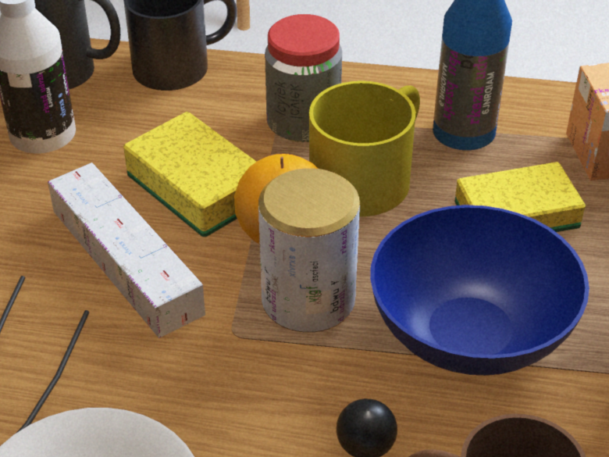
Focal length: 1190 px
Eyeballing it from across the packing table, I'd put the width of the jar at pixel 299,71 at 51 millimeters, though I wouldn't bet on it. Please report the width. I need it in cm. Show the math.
Distance: about 104.1 cm
Edges: (265, 78), (341, 78)
Size in pixels = 341 - 265 = 76 px
Real size = distance * size in pixels / focal length = 104.1 * 76 / 1190 = 6.6 cm
